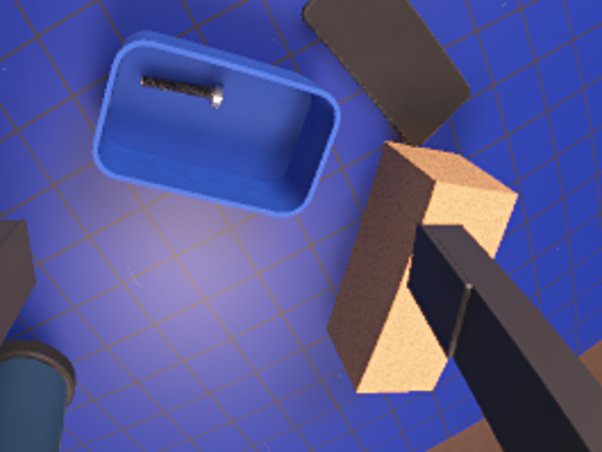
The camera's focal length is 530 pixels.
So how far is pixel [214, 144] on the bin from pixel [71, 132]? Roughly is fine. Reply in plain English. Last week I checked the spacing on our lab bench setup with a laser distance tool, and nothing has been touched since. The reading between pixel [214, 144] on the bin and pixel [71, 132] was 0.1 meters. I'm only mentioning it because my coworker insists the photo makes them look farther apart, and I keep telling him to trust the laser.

As the crow flies, pixel [214, 144] on the bin to pixel [71, 132] is 0.1 meters.

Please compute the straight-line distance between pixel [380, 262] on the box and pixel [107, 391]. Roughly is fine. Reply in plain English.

Going straight from pixel [380, 262] on the box to pixel [107, 391] covers 0.27 meters.

